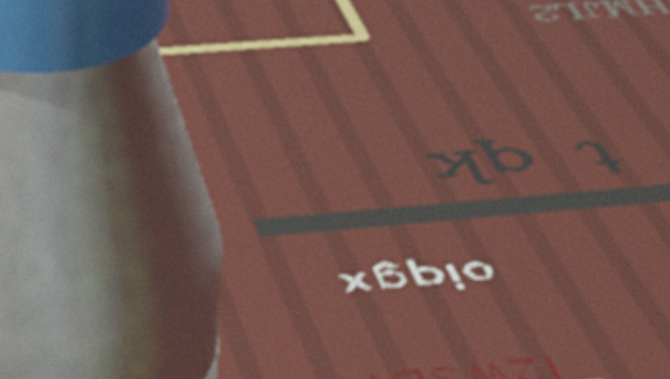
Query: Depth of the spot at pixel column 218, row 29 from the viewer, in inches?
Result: The depth is 20.7 inches.
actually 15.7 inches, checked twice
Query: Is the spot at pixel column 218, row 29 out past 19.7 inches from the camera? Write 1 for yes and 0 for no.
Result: 0
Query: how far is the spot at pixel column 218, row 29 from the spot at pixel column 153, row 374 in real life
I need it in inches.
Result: It comes to 8.2 inches.
